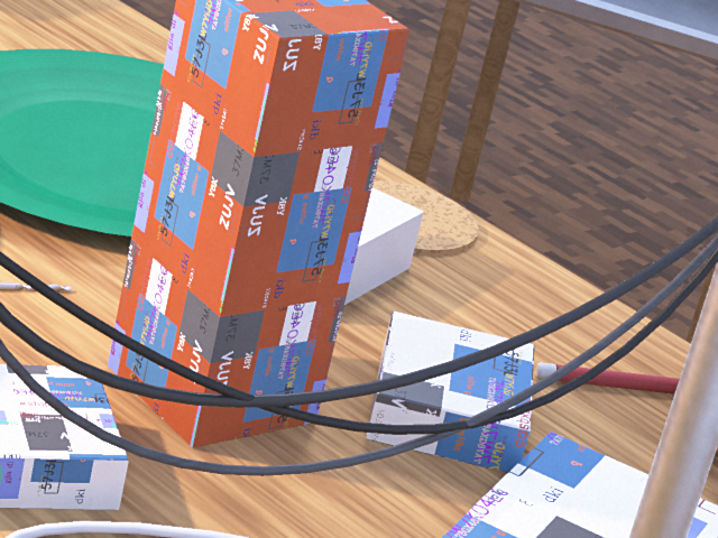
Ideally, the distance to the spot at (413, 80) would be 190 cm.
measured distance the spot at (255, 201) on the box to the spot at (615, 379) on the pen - 27.4 cm.
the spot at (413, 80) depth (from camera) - 345.1 cm.
